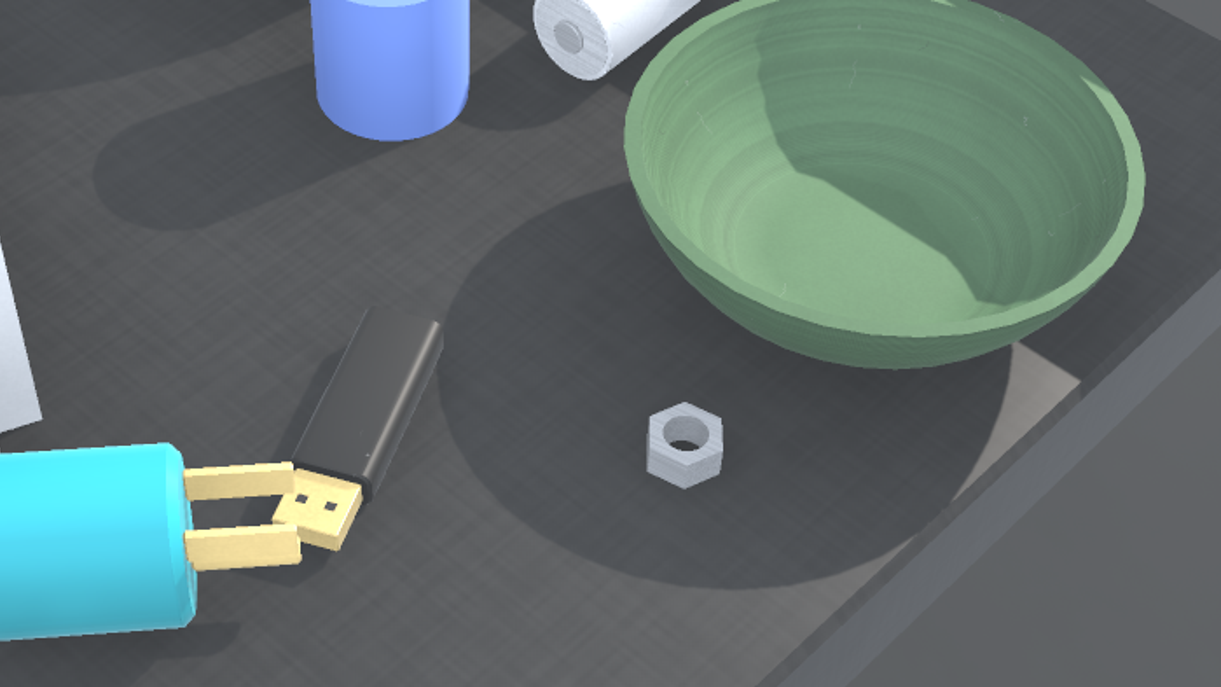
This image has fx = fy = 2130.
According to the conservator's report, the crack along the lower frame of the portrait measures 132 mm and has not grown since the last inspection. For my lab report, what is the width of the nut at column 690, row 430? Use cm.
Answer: Around 1.3 cm.
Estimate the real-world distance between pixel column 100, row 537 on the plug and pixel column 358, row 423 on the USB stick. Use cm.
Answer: Around 6 cm.
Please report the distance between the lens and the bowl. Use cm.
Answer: Around 42.2 cm.
